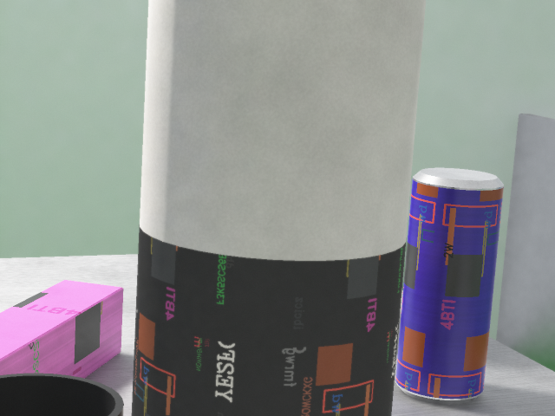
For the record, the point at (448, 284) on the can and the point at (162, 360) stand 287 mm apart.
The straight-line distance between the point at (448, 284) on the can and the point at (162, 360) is 287 mm.
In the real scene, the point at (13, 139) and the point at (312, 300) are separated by 2501 mm, point to point.
